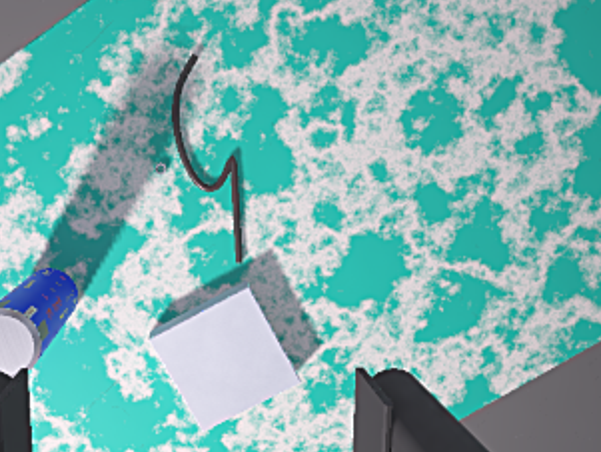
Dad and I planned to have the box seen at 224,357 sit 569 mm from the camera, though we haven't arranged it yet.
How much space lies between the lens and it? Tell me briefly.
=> Close to 491 mm.
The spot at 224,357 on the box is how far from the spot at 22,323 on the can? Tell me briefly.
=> Somewhere around 198 mm.
